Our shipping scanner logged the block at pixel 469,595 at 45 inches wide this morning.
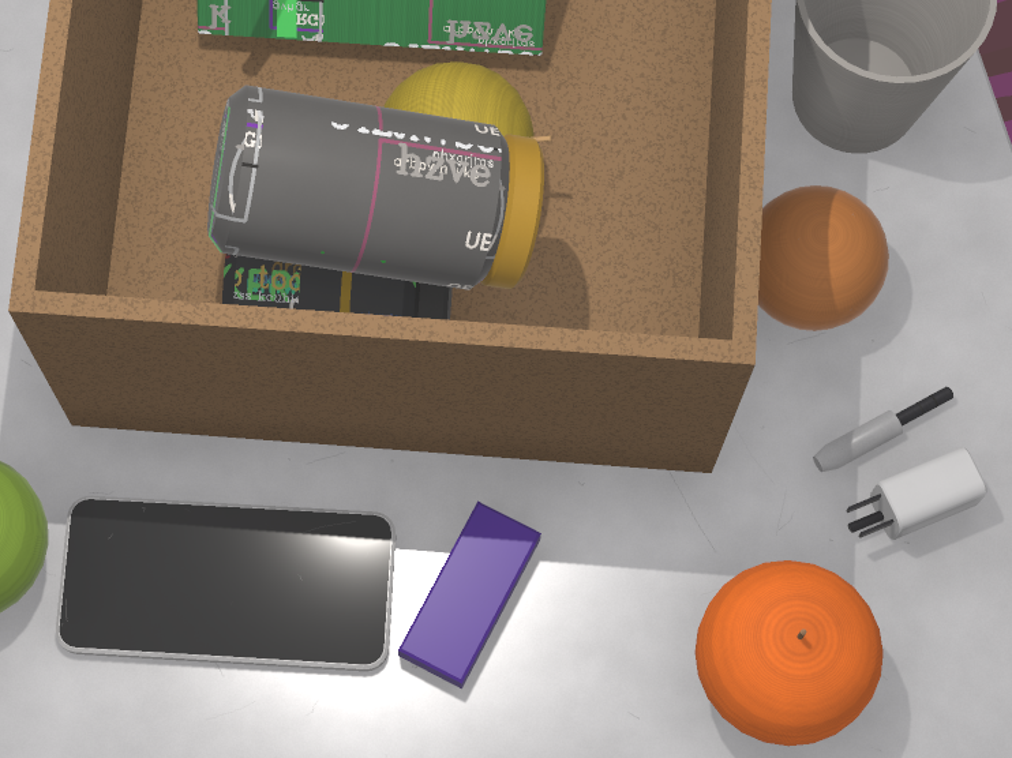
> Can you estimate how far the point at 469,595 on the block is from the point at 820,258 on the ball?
Looks like 8.6 inches.
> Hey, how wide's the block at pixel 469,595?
It looks closer to 1.3 inches, so I'd double-check that 45 inches.
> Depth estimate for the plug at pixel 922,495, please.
It's roughly 42.9 inches from the lens.
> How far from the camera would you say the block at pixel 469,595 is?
About 43.3 inches from the camera.
